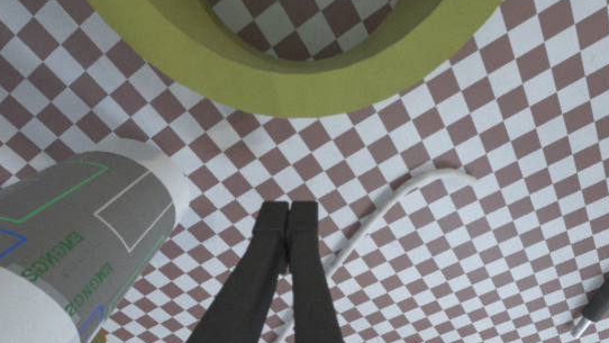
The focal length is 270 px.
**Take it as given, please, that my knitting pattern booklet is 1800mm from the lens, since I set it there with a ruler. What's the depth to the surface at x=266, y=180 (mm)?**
Approx. 125mm

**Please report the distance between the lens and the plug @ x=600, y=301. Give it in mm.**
Approx. 147mm

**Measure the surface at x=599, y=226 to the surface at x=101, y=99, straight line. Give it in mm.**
Approx. 240mm

